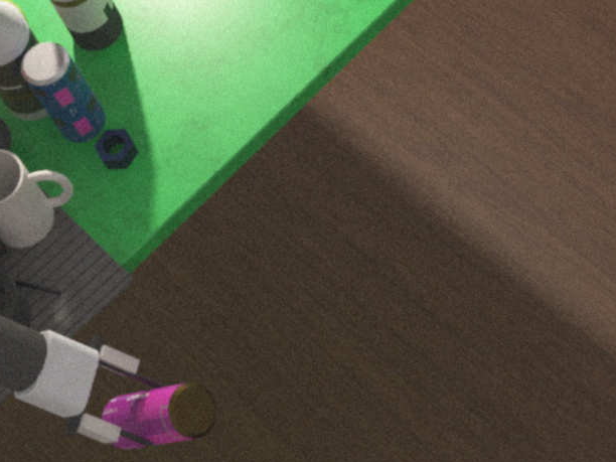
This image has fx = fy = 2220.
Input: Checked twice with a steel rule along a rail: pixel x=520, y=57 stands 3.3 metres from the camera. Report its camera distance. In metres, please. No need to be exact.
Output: 3.3
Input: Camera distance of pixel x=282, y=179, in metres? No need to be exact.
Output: 3.3
